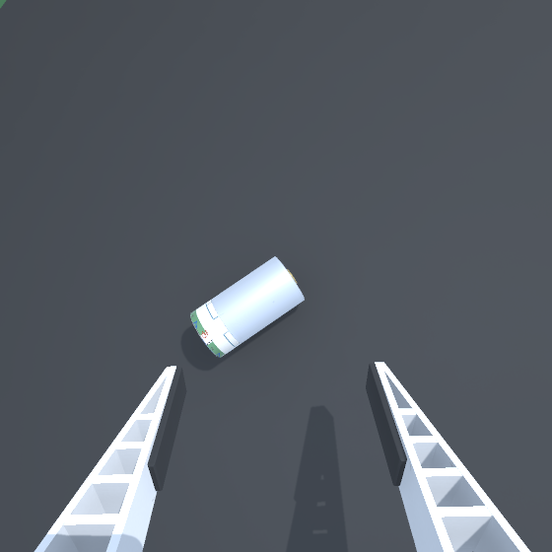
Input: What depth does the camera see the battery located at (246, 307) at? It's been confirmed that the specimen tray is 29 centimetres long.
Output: I'd say 17.1 centimetres.
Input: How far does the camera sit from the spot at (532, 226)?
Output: Close to 18.6 centimetres.
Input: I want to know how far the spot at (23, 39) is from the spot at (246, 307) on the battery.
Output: It comes to 33.1 centimetres.
